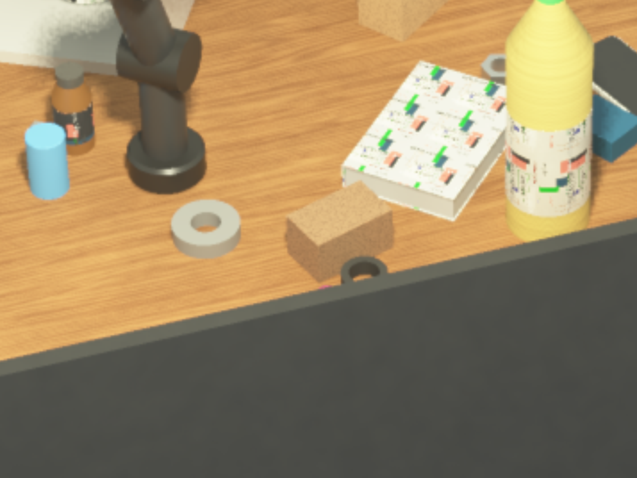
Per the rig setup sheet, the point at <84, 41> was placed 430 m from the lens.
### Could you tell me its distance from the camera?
It looks closer to 430 cm, so I'd double-check that 430 m.

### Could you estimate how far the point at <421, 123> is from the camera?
416 cm

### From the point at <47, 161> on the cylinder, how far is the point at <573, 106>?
57 cm

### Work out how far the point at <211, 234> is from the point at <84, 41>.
36 cm

